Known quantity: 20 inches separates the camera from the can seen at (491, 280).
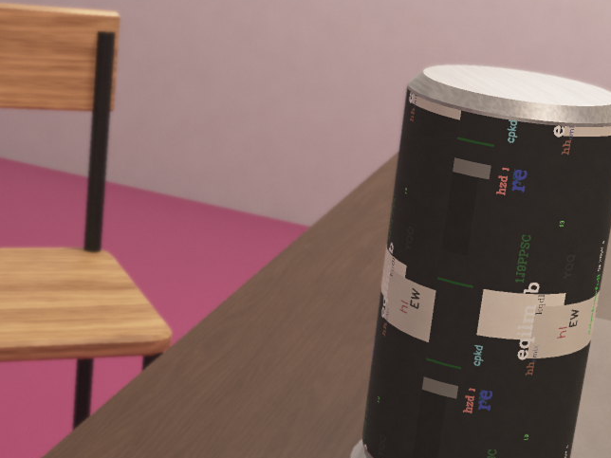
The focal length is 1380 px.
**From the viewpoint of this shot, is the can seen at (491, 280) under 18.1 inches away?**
No

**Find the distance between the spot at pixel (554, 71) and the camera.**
~202.3 inches

